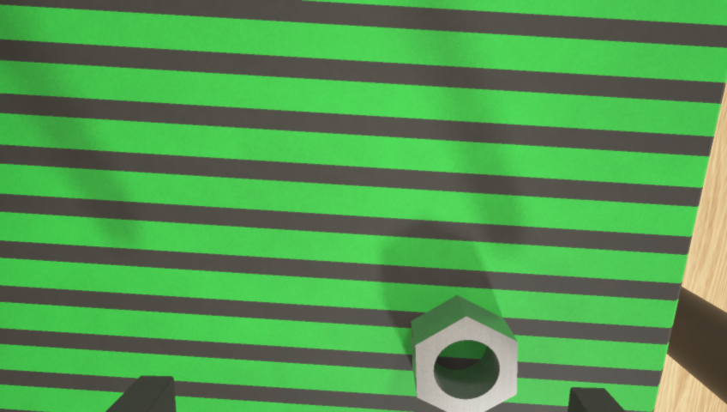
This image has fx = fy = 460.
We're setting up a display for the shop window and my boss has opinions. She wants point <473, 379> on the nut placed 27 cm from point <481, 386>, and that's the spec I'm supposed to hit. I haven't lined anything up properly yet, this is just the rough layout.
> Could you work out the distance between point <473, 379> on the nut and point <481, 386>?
0.4 cm
